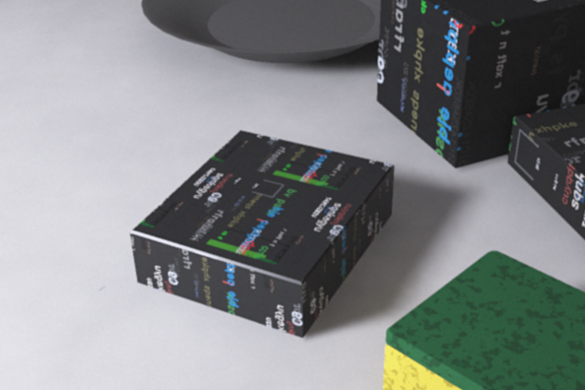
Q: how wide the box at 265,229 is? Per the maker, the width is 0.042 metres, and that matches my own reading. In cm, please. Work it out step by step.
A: Real size = 4.2 cm (your figure)
Answer: 4.2 cm
